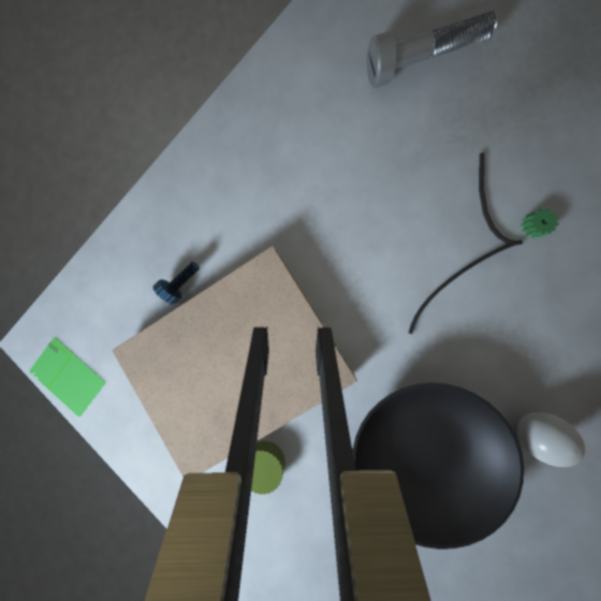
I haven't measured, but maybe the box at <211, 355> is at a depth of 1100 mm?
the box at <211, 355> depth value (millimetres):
242
